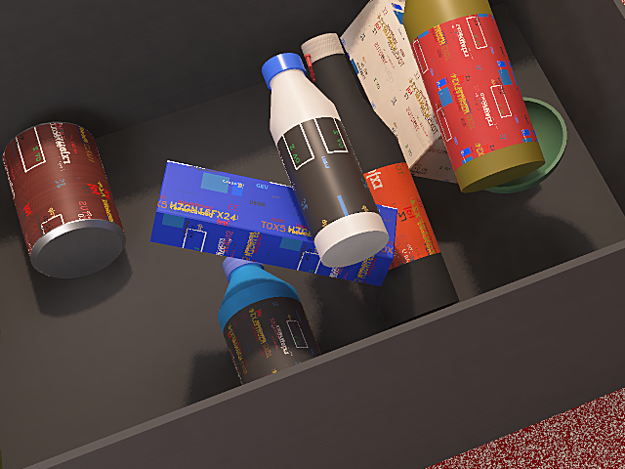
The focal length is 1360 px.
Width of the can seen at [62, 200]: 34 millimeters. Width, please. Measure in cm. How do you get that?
Actual size: about 3.4 cm (given)
There's nothing to calculate: the width is 3.4 cm.
